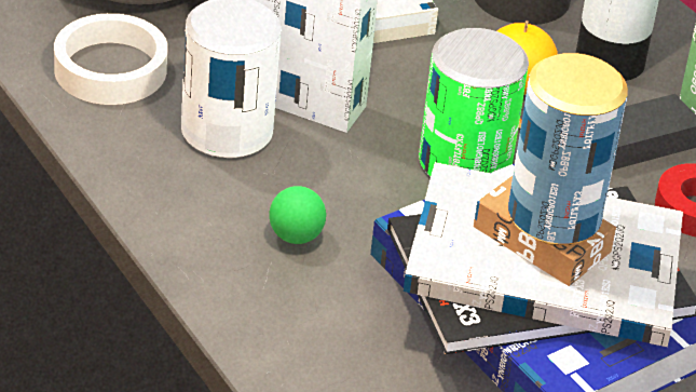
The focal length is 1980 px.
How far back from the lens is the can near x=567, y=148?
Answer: 4.3 feet
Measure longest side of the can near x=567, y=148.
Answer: 0.4 feet
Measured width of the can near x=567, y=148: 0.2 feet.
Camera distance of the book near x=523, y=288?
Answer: 4.3 feet
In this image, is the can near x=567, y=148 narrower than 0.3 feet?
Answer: Yes
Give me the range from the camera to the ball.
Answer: 4.6 feet
